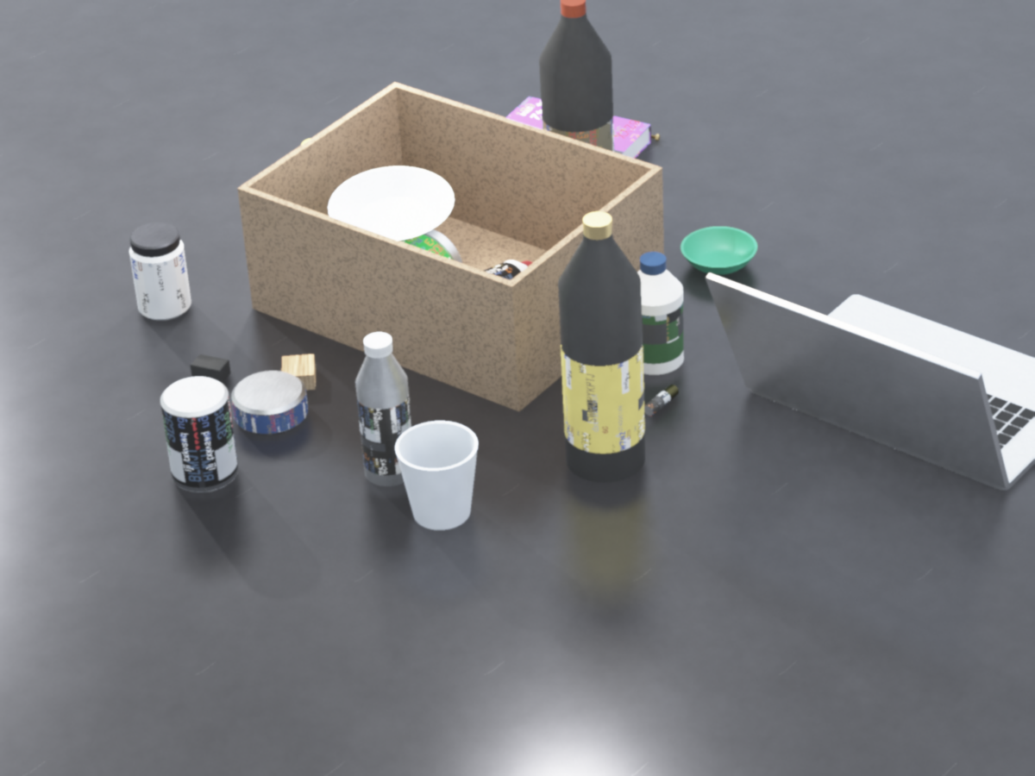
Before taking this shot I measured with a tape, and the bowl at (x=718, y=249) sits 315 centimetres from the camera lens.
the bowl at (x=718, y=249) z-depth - 315 centimetres
